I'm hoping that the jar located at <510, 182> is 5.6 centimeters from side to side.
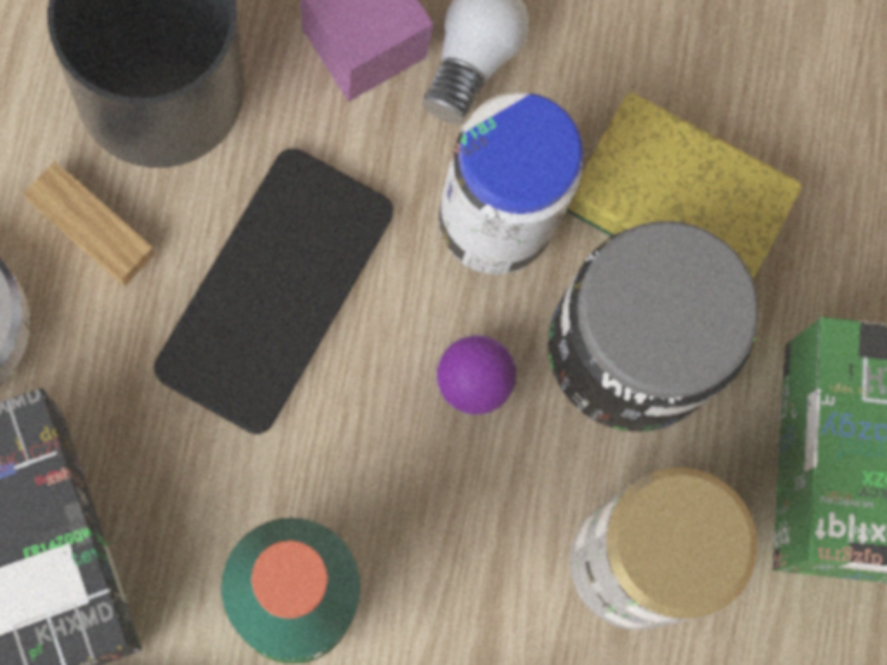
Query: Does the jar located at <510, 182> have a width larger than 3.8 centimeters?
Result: Yes.
